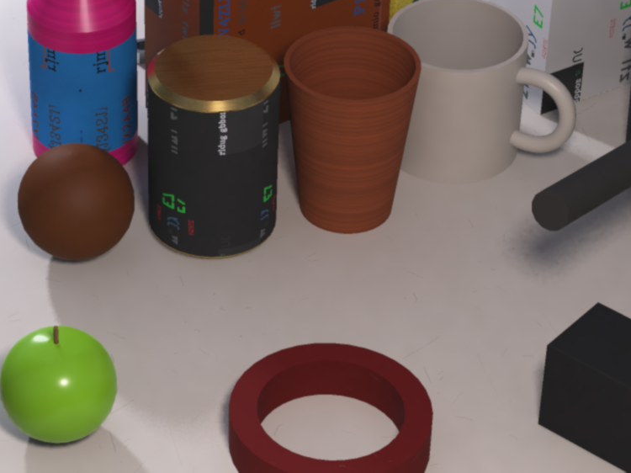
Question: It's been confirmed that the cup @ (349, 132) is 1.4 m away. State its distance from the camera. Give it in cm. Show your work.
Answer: Depth = 140.0 cm (as stated)
Answer: 140.0 cm
